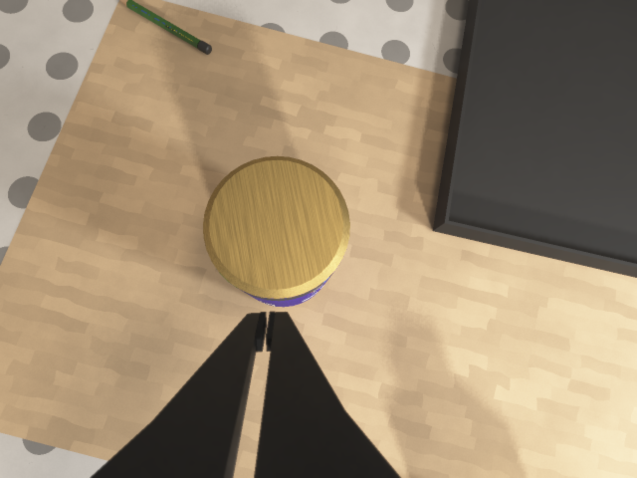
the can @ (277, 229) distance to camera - 19 centimeters
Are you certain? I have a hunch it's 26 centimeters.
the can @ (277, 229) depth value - 19 centimeters
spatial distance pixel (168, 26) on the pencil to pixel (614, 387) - 45.8 centimeters
